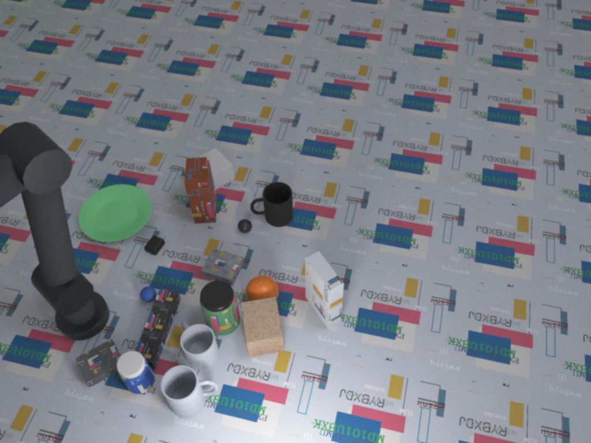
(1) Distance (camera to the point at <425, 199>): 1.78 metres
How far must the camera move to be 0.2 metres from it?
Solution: 1.58 metres
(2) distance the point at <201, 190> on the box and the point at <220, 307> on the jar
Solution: 0.36 metres
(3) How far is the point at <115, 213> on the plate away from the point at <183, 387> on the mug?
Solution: 0.6 metres
